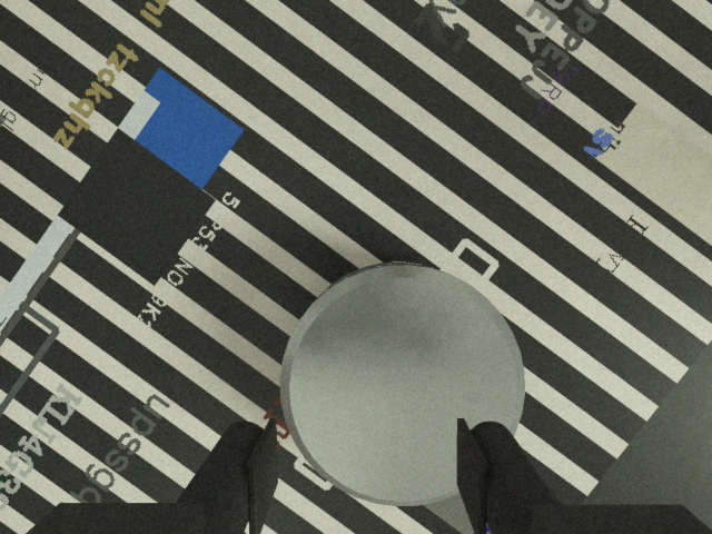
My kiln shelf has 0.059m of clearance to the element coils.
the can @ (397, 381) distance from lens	0.158m.
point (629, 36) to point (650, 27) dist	0.009m.
